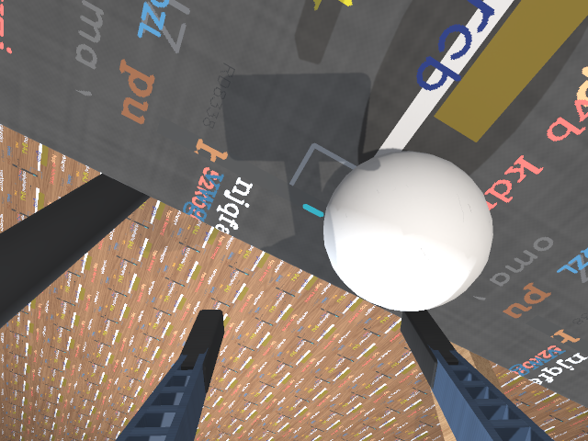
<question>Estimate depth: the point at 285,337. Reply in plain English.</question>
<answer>1458 millimeters, roughly.</answer>
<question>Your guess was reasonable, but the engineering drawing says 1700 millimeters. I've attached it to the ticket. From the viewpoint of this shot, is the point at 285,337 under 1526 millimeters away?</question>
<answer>no</answer>
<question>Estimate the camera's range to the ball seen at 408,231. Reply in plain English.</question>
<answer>It's 105 millimeters away.</answer>
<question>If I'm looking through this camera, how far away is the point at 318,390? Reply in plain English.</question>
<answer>The camera is 1918 millimeters from the point at 318,390.</answer>
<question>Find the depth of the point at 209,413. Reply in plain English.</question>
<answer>Depth: 2200 millimeters.</answer>
